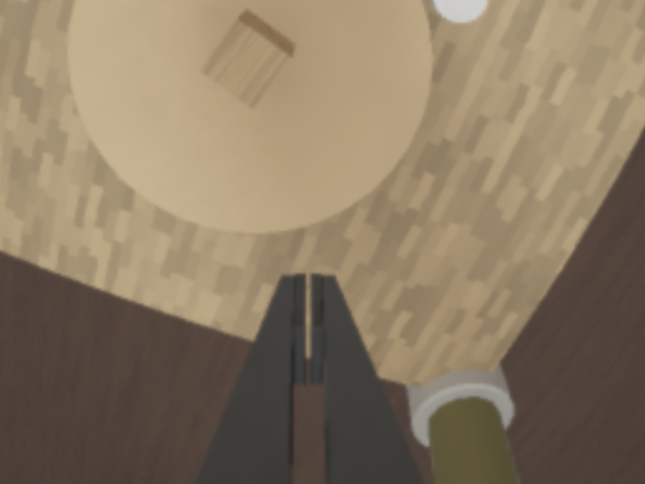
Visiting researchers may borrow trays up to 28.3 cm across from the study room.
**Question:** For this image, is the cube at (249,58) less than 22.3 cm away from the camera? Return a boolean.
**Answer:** false

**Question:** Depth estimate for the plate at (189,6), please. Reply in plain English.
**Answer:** About 34.3 cm.

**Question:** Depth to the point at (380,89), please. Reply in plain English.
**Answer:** Looks like 36.3 cm.

